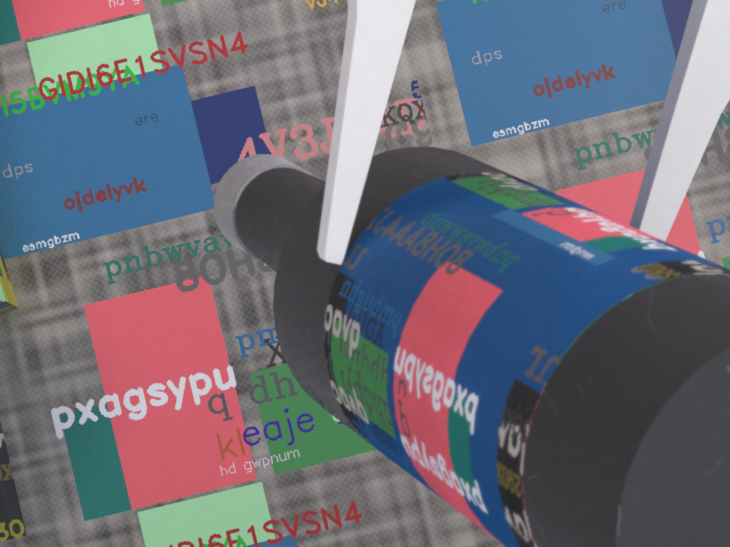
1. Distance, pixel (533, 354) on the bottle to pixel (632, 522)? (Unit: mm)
53 mm.
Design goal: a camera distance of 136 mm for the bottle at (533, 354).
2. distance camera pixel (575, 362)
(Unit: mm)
486 mm.
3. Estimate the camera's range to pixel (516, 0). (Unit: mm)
972 mm.
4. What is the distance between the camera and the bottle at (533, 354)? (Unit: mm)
500 mm.
